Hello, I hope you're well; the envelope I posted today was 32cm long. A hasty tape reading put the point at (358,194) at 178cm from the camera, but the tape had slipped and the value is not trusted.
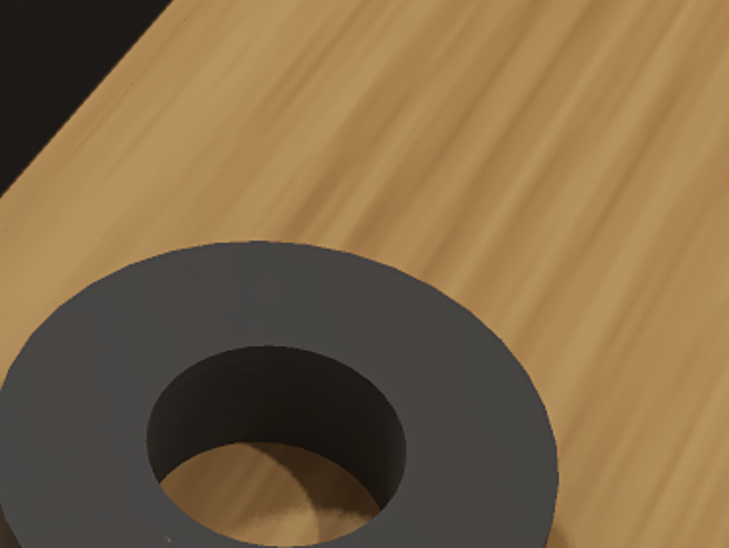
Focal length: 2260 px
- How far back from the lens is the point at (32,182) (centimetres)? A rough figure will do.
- 33cm
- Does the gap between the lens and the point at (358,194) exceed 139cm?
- No
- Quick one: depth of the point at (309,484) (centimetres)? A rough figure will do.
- 30cm
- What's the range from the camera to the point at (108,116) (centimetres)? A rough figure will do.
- 34cm
